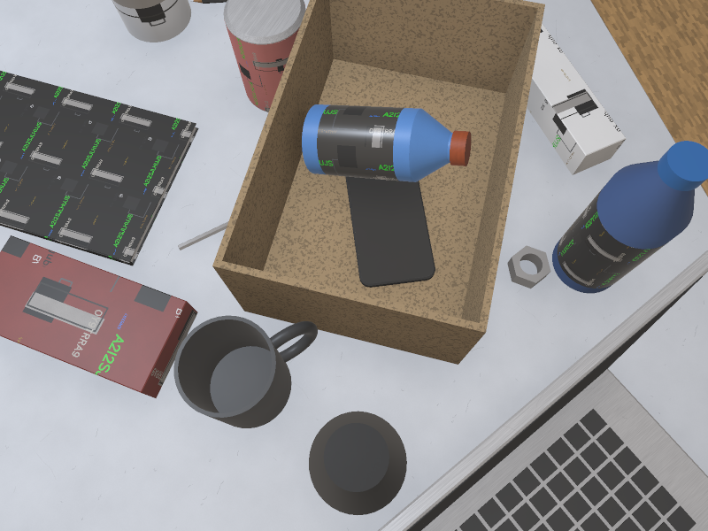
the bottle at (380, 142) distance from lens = 49 cm
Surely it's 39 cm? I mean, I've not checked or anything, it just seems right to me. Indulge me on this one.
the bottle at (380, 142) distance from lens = 49 cm
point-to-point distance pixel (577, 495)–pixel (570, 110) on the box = 35 cm
